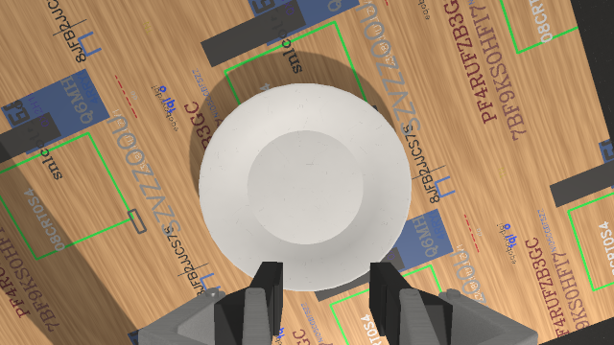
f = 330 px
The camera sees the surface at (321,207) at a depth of 40.4 centimetres.
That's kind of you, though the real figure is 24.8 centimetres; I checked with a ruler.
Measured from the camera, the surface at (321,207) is 24.8 centimetres away.
